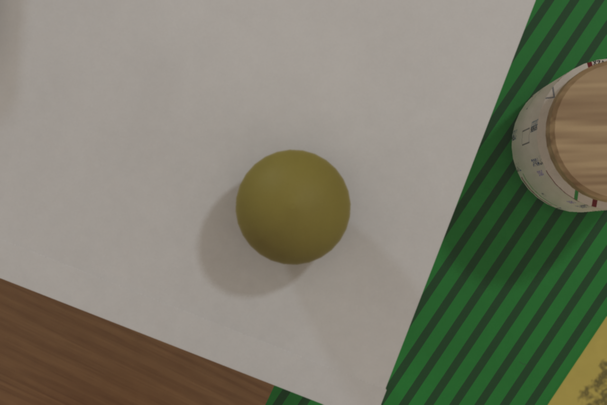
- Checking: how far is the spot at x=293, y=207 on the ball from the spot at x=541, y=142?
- 24.3cm
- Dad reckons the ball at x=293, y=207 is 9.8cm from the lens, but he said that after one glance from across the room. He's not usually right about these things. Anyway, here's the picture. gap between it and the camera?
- 44cm
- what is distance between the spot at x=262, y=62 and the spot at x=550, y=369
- 32.6cm
